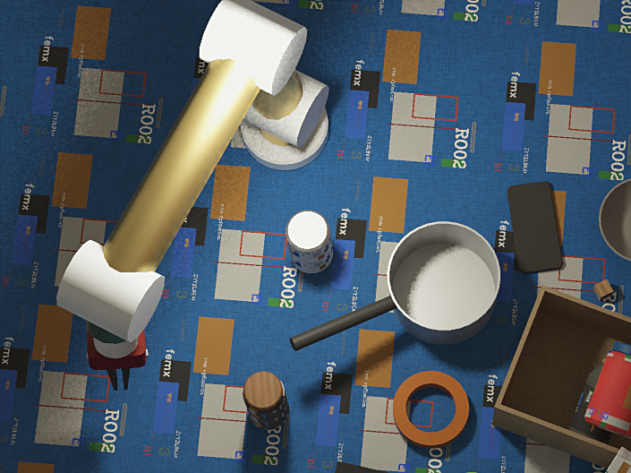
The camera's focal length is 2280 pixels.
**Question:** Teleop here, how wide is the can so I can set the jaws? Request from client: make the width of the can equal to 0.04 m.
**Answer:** 0.06 m.

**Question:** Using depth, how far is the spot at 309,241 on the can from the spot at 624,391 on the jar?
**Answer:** 0.52 m.

